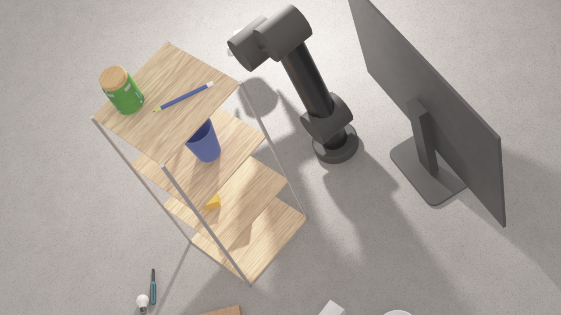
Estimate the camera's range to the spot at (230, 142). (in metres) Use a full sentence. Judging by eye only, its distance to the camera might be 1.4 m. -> Relative to the camera, the spot at (230, 142) sits at a depth of 1.79 m.
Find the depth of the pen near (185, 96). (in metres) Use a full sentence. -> The distance from the camera to the pen near (185, 96) is 1.63 m.
